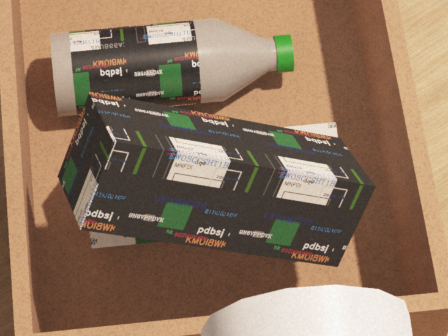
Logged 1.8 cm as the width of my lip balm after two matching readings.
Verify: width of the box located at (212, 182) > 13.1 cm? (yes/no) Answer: no
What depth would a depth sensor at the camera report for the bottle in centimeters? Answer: It's about 120 cm away.
